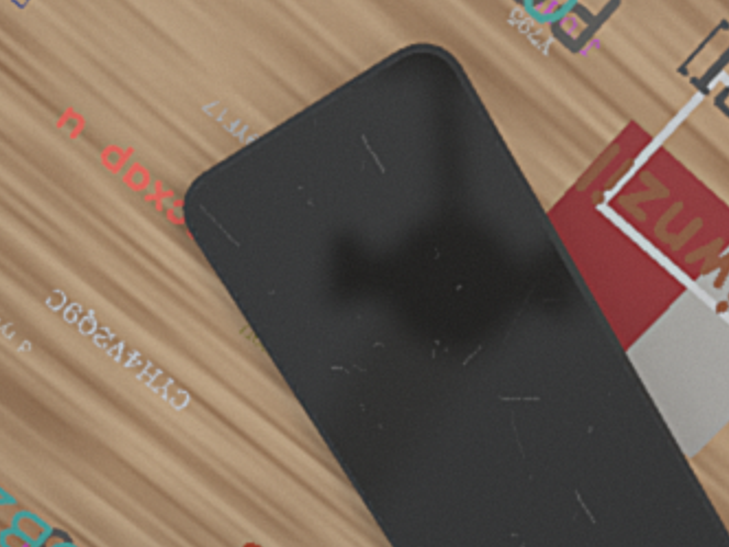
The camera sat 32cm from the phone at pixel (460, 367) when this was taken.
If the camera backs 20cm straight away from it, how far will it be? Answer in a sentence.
That comes to 52cm.
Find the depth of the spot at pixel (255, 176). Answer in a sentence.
That's 31.2cm.
